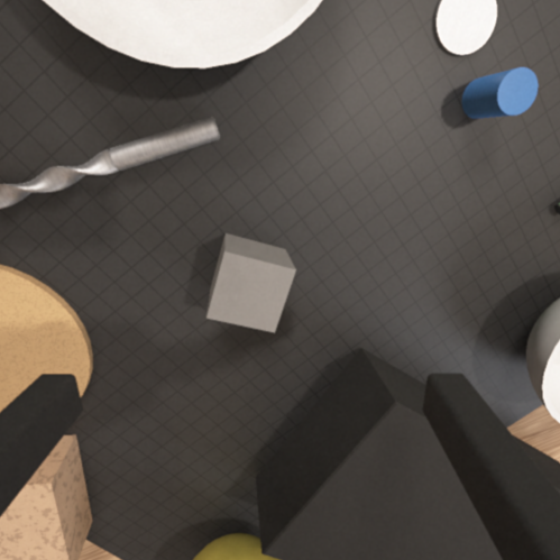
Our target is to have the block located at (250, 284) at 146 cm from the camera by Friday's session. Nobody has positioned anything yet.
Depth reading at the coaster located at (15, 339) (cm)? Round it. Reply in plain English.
Looks like 16 cm.

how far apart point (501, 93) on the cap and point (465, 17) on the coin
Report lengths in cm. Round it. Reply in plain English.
I'd say 4 cm.

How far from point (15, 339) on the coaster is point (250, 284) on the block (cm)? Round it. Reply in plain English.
roughly 11 cm

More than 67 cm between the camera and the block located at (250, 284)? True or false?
false

